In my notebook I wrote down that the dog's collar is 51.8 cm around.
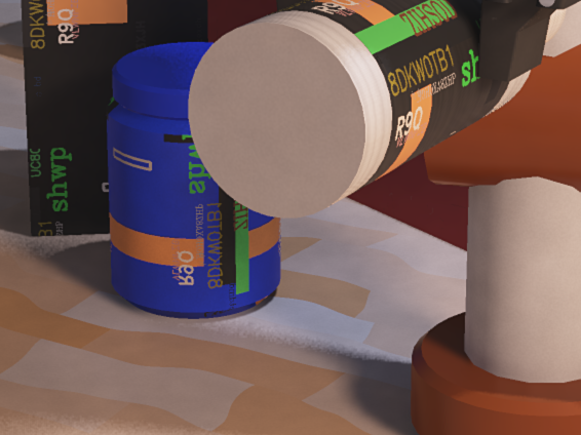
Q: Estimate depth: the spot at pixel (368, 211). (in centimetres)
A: 126.5
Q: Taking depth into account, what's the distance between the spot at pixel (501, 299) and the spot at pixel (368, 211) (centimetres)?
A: 28.5
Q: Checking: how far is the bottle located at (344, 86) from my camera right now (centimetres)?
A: 58.6
